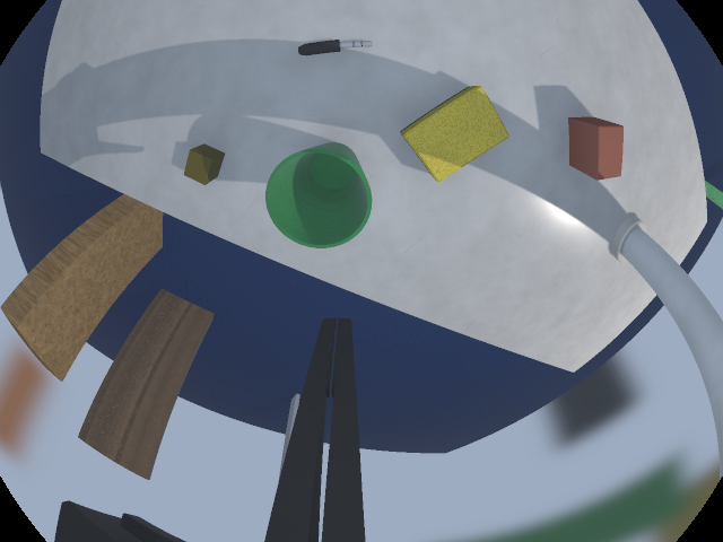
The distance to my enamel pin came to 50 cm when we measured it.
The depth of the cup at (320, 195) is 25 cm.
